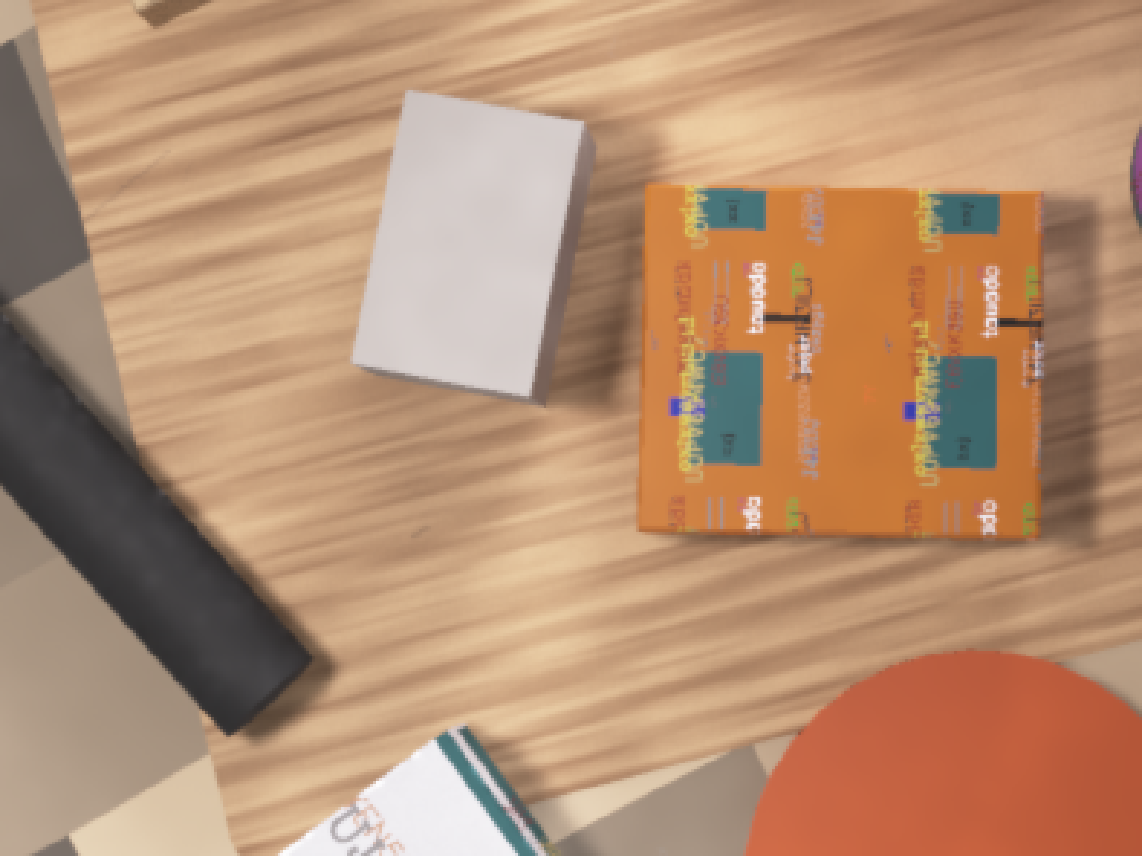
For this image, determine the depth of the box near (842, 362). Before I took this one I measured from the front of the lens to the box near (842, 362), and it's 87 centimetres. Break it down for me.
Depth ~ 87.0 cm (as stated)
No estimate is needed, so the answer is 87.0 cm.
